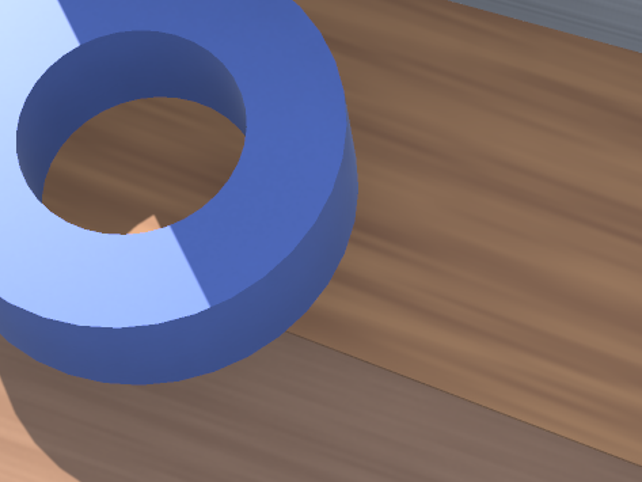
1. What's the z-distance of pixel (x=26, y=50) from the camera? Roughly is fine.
38 centimeters.
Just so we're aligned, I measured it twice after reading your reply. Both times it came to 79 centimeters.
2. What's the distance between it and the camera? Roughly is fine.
79 centimeters.
